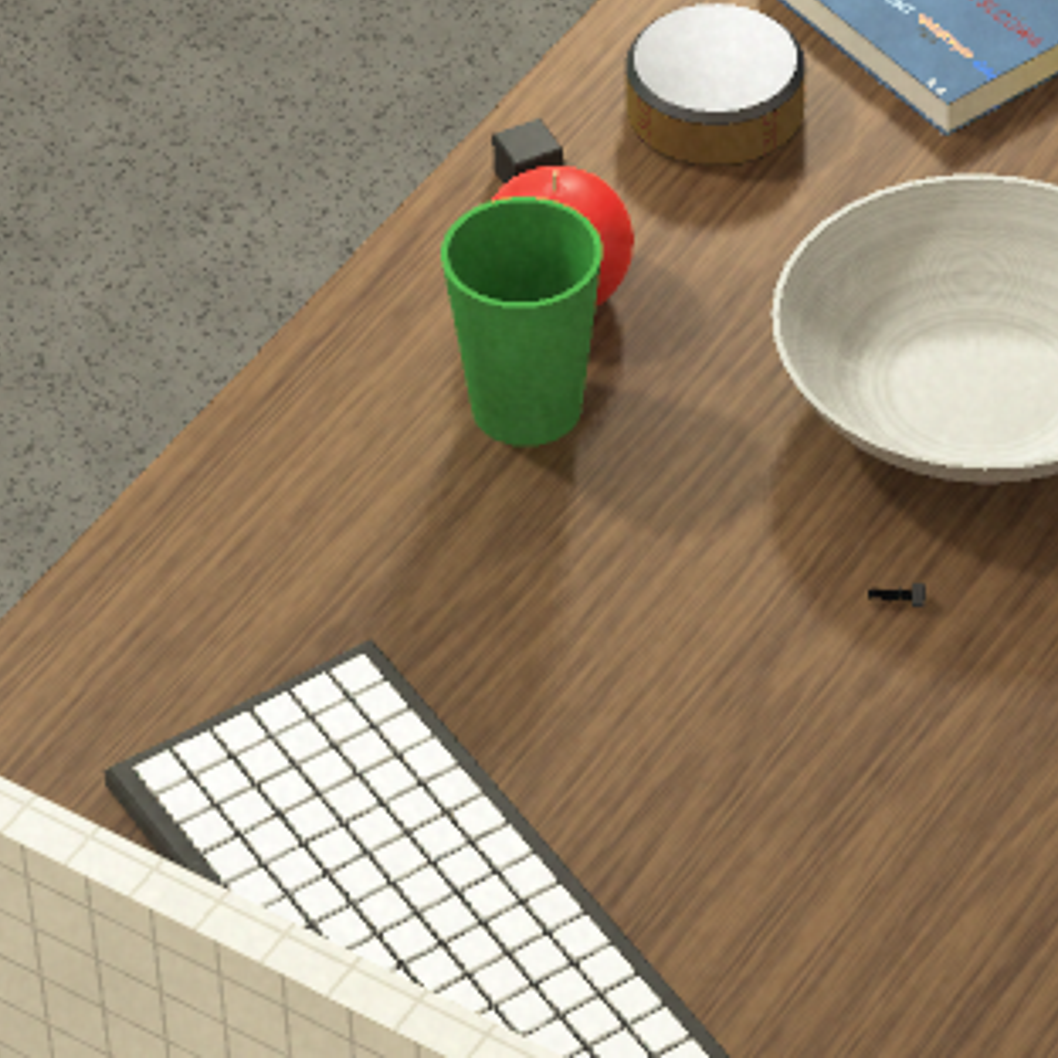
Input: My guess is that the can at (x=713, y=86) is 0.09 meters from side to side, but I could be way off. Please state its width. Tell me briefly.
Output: 0.08 meters wide.
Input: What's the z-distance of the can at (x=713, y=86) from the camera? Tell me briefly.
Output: Looks like 2.4 meters.
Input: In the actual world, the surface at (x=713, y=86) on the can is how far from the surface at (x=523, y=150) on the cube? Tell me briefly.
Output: Around 0.1 meters, point to point.
